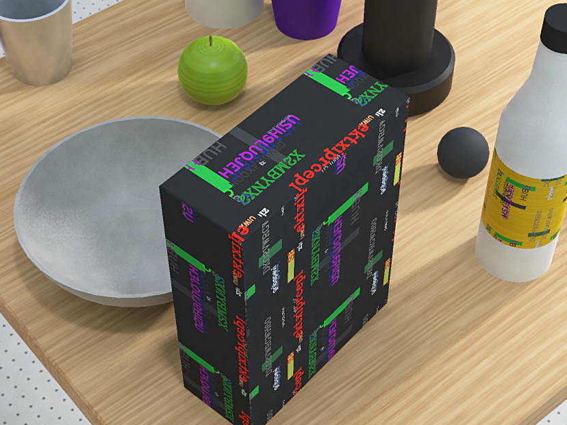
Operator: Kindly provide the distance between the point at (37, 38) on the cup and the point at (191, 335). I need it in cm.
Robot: 35.3 centimeters
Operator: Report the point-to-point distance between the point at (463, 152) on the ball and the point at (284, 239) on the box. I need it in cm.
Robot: 29.4 centimeters
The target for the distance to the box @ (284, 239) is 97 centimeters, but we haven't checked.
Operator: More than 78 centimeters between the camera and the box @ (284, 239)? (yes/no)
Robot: no
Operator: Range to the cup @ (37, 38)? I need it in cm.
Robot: 95.9 centimeters
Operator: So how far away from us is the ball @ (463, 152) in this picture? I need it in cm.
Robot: 90 centimeters
